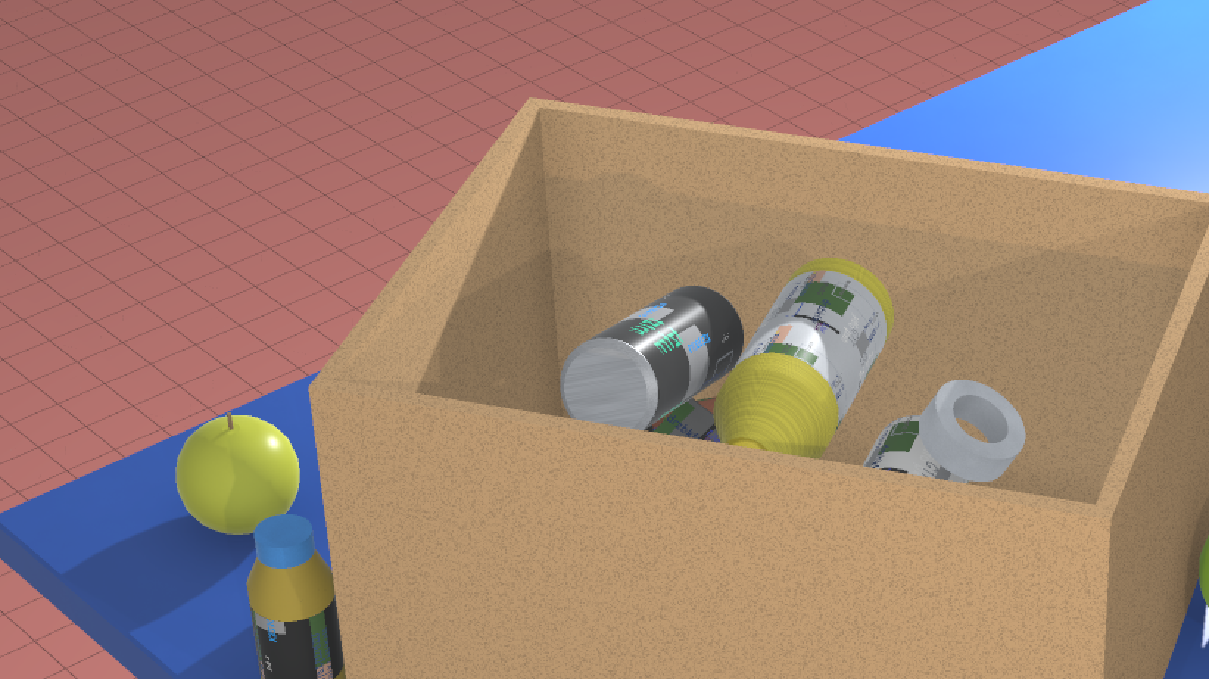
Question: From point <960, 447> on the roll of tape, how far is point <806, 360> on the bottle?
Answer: 9 centimetres.

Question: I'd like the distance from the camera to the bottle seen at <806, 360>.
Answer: 170 centimetres.

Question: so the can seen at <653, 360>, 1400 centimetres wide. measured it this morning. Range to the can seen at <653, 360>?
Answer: 166 centimetres.

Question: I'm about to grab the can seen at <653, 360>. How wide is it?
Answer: 1400 centimetres can't be right. It looks like about 5 centimetres.

